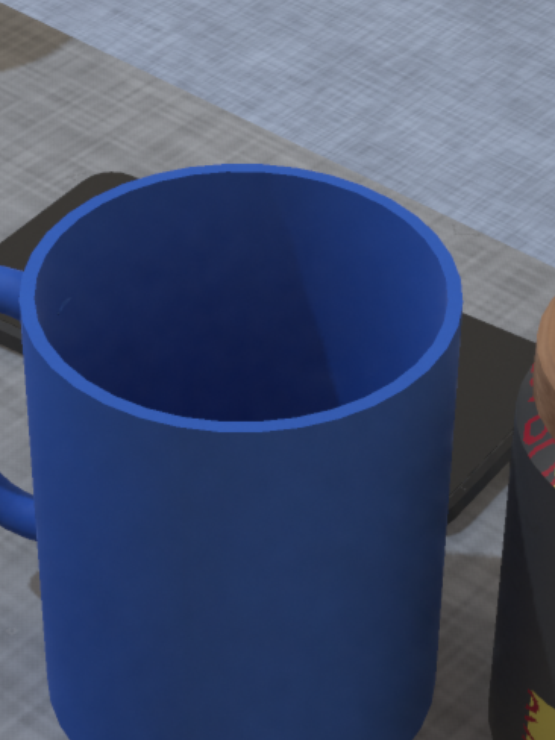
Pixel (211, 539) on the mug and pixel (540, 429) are 6.8 cm apart.
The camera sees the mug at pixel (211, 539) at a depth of 47.6 cm.
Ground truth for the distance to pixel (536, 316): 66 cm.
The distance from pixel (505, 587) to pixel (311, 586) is 4.6 cm.
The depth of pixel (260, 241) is 53.4 cm.
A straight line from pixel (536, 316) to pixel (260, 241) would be 14.7 cm long.
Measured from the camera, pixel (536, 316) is 66 cm away.
